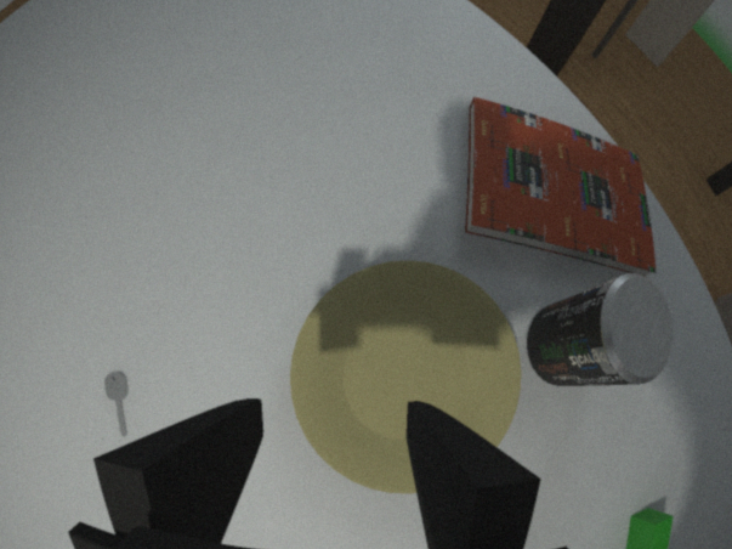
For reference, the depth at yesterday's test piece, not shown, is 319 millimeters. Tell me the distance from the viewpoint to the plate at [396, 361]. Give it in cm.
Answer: 27.8 centimetres
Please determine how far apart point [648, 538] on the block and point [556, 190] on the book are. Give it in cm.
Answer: 36.4 centimetres
